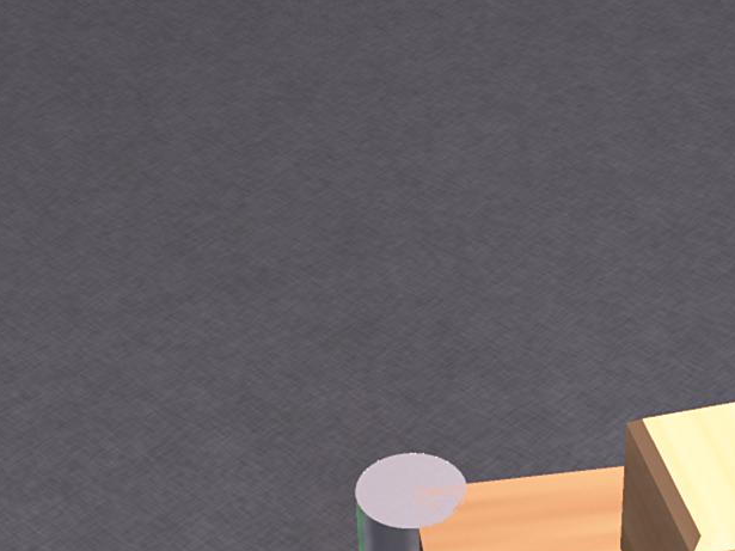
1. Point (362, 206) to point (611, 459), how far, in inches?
Approx. 21.7 in.
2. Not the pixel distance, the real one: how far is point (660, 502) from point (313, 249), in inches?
Approx. 89.5 in.
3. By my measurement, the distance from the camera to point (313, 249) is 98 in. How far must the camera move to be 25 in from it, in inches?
73 in.
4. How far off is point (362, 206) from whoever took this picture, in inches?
Approx. 100.7 in.
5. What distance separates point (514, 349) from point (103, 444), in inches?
Approx. 18.4 in.
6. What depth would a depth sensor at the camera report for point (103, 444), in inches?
Approx. 87.3 in.
